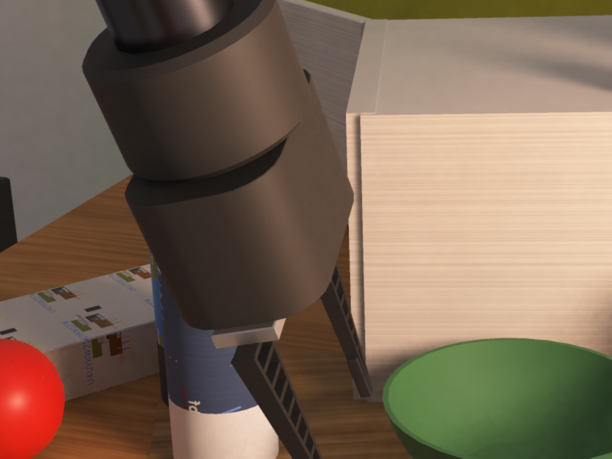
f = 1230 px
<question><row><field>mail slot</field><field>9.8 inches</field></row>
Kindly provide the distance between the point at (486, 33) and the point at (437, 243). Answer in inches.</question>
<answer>9.8 inches</answer>
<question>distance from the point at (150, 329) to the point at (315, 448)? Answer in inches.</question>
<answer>13.4 inches</answer>
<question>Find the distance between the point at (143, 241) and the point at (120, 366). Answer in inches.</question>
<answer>10.5 inches</answer>
